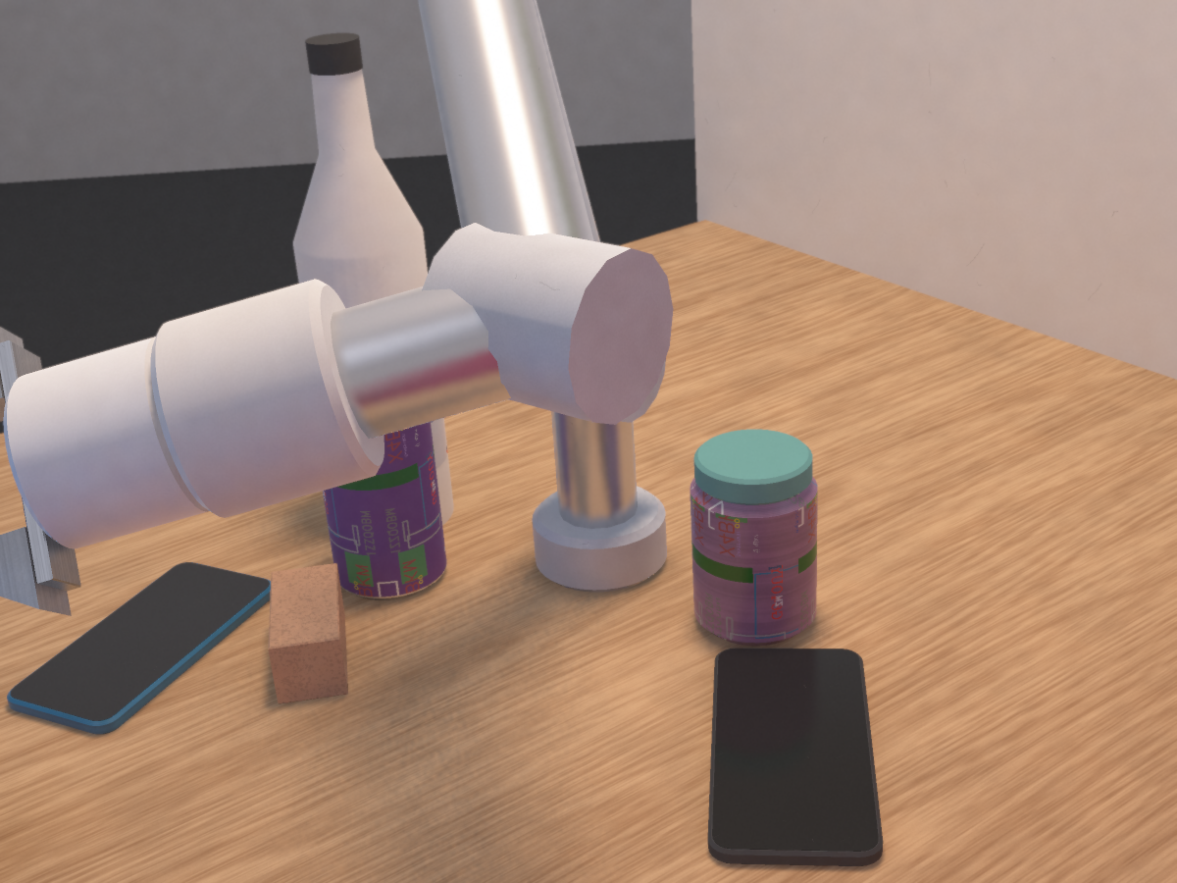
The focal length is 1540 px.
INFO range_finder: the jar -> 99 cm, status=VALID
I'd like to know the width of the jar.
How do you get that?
Distance from the camera = 99.0 cm (from the question)
Endpoints: (691, 537), (816, 537)
Size in pixels = 816 - 691 = 125 px
Actual size = distance from the camera * size in pixels / focal length = 99.0 * 125 / 1540 = 8.0 cm
